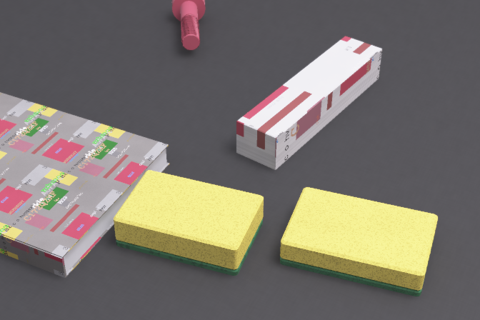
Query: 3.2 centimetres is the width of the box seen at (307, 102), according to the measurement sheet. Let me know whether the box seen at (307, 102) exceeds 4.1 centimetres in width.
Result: No.
